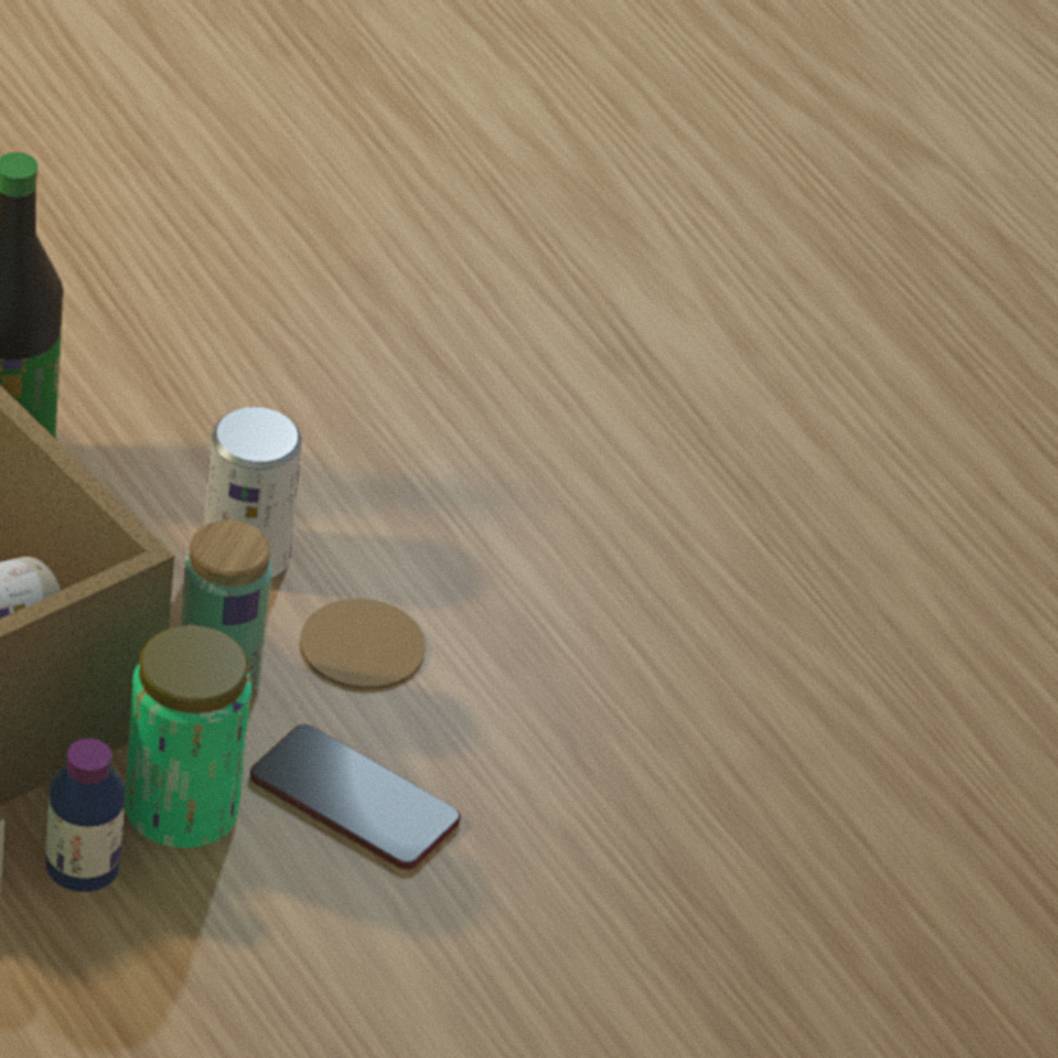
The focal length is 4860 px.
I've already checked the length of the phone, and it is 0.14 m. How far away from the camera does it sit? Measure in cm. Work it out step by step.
Actual size ≈ 14.0 cm (your figure)
Edge pixels: (271, 747), (437, 844)
Apparent size = √((437 - 271)² + (844 - 747)²) = 192 px
Depth = focal length × actual size / apparent size = 4860 × 14.0 / 192 = 354.4 cm
